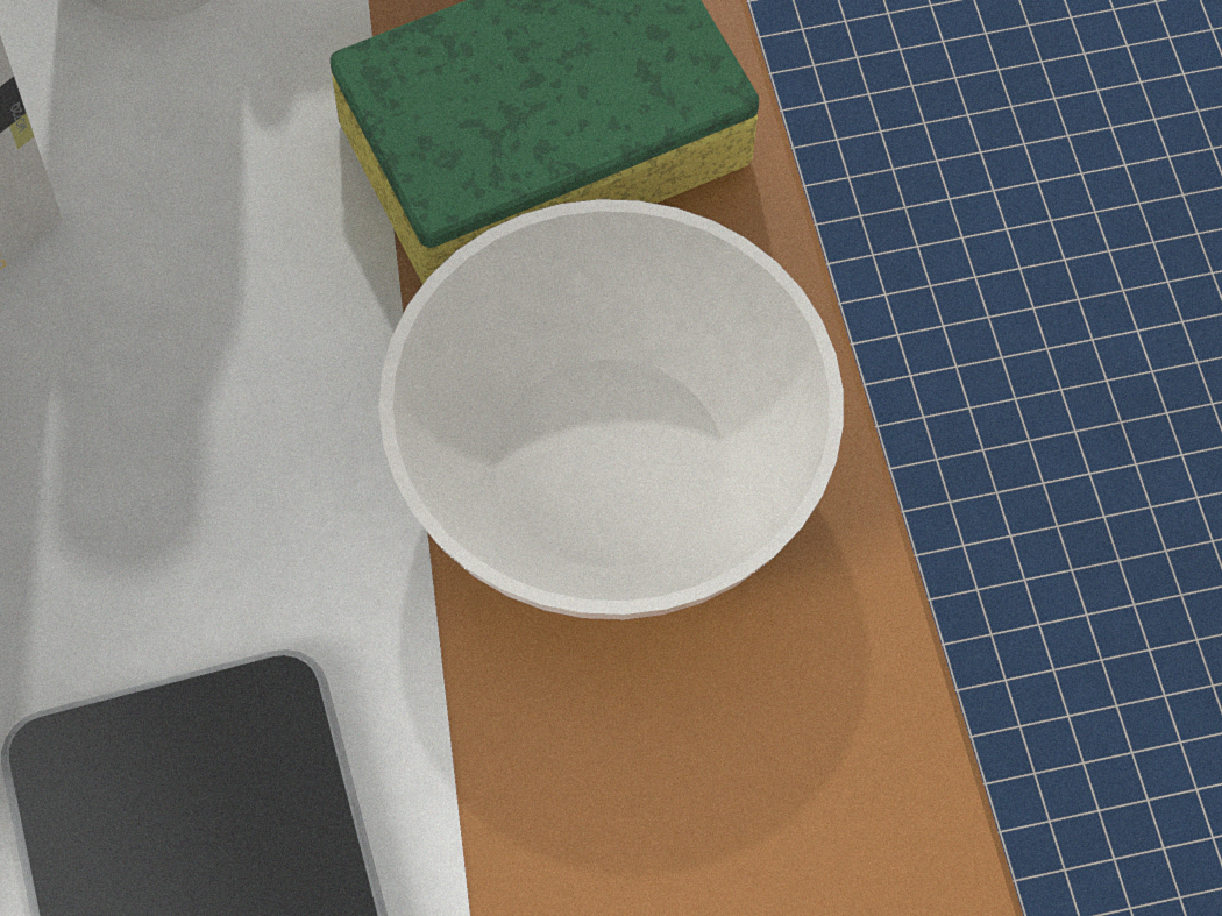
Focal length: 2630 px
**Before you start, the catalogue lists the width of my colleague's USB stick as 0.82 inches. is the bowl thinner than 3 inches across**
no

